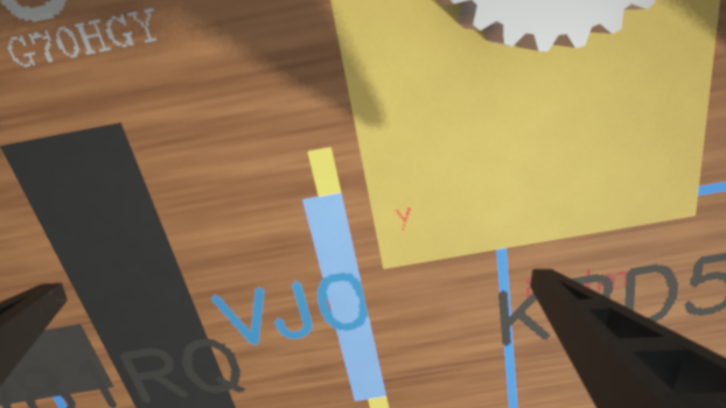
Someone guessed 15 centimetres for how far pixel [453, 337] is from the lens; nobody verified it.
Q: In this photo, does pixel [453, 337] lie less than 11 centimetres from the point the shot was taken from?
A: no
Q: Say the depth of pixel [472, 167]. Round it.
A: Its depth is about 12 centimetres.
